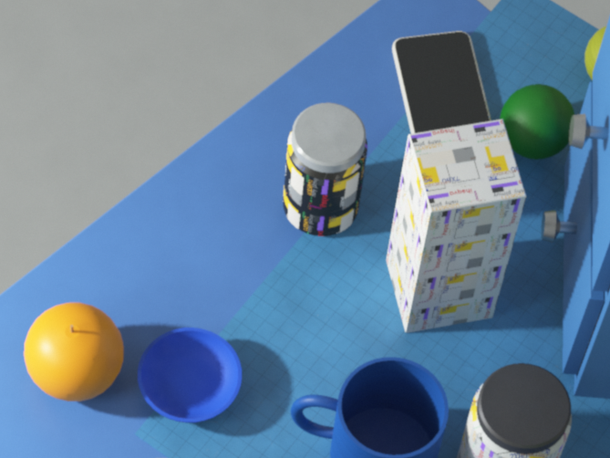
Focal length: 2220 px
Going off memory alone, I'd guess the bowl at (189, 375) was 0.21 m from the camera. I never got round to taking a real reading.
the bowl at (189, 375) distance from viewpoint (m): 1.86
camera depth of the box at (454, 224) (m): 1.74
